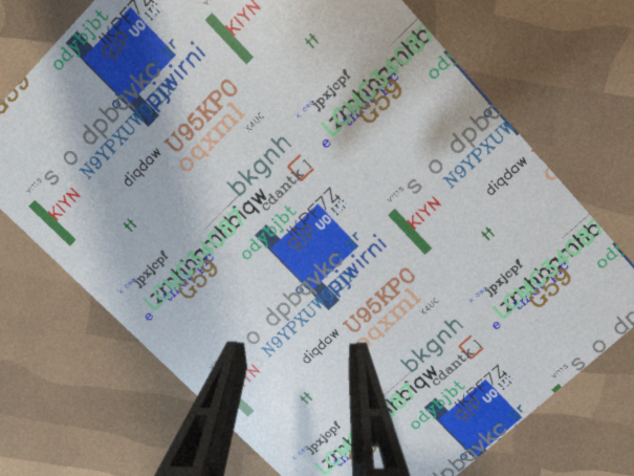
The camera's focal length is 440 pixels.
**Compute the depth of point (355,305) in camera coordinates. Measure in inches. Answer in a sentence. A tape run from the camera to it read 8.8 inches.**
I'll go with the given 8.8 inches.

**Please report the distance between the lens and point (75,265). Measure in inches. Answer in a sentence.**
It's 9 inches away.

